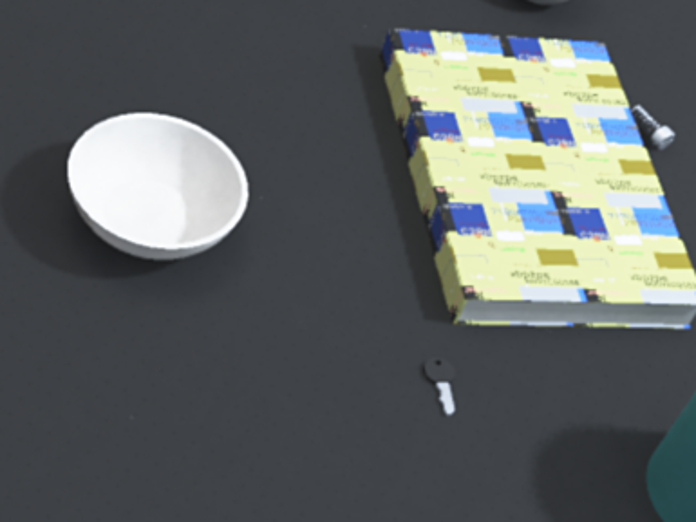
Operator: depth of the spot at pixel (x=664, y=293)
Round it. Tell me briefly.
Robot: 109 centimeters from the camera.
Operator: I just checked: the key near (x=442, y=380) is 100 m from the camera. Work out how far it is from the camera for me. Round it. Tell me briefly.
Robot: That 100 m doesn't fit this picture. I'd estimate 103 centimeters.
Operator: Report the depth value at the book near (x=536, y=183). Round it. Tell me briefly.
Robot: 113 centimeters, roughly.
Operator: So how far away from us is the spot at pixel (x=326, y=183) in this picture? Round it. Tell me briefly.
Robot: About 111 centimeters.
